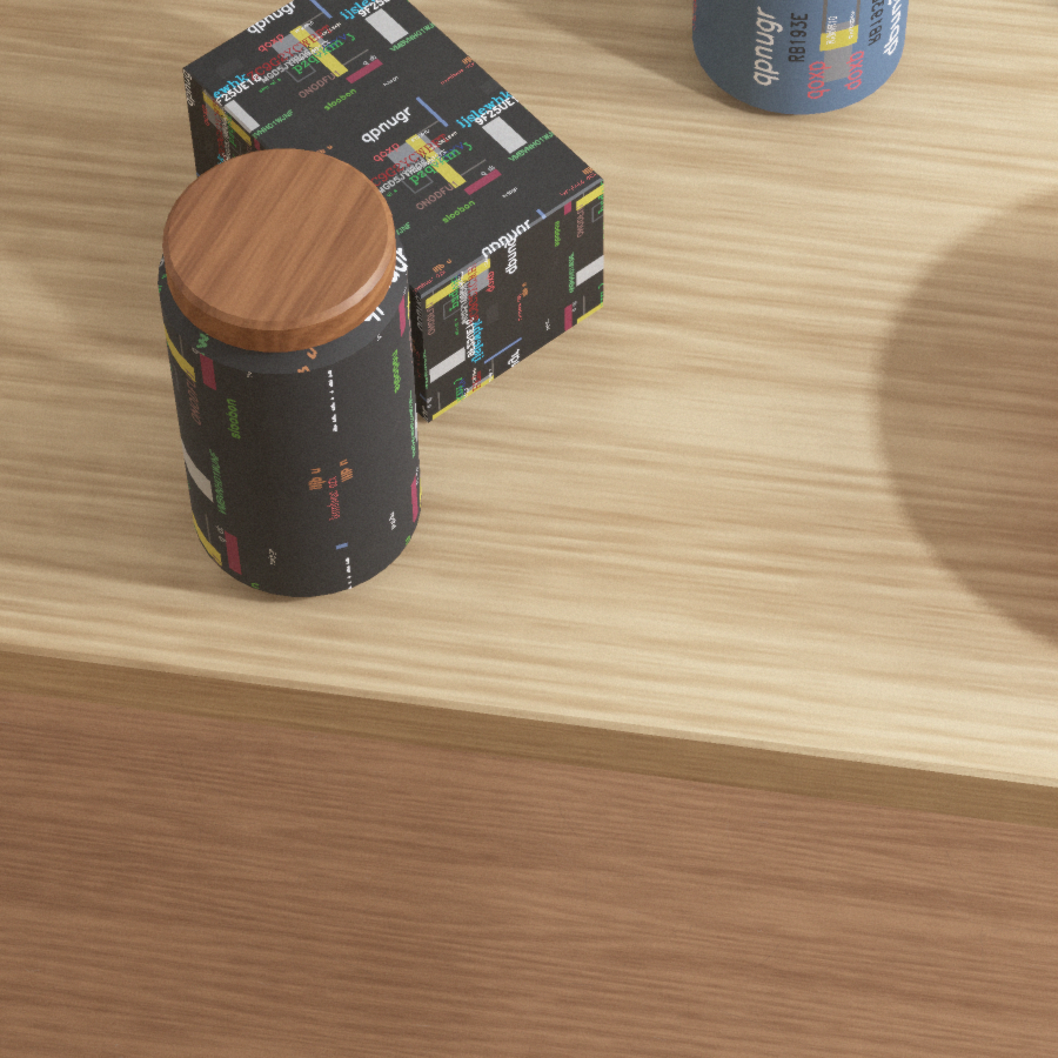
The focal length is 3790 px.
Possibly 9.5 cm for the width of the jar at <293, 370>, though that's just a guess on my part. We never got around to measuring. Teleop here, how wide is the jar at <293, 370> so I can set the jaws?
Roughly 7.6 cm
